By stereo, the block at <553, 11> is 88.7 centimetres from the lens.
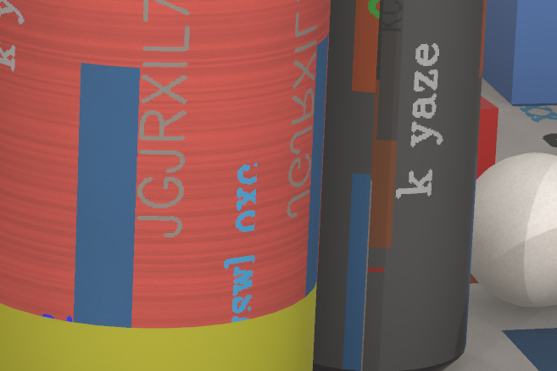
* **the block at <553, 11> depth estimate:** 88.7 centimetres
